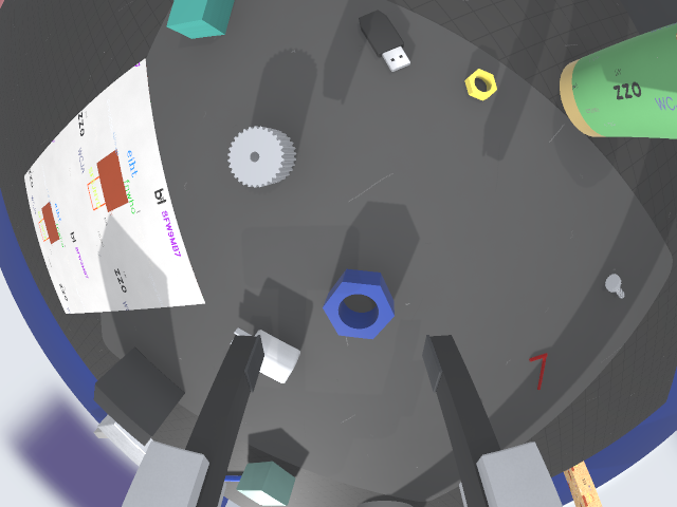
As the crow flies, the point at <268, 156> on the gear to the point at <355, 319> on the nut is 115 millimetres.
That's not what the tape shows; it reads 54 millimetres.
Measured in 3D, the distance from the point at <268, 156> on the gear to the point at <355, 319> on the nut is 54 millimetres.
